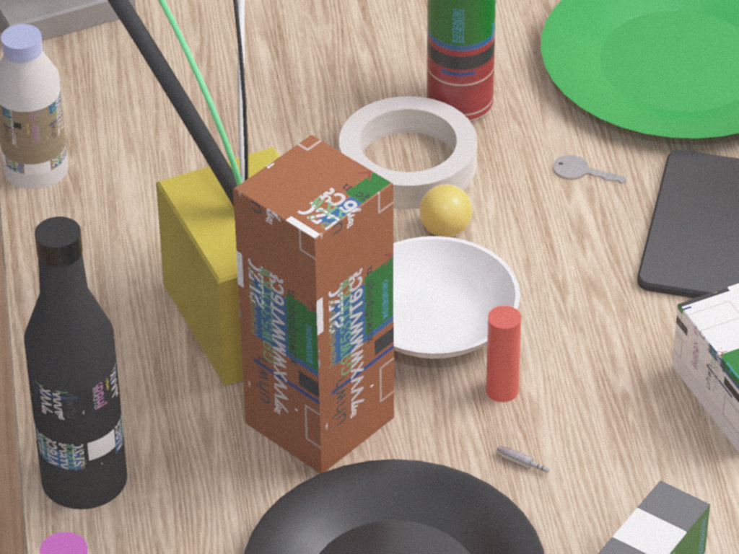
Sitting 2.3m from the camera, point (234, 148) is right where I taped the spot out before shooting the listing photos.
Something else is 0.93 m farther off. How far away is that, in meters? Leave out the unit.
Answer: 3.23
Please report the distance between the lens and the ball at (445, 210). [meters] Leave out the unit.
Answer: 2.19
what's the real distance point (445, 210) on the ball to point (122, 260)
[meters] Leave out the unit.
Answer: 0.25
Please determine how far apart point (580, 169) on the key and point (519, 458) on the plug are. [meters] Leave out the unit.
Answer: 0.32
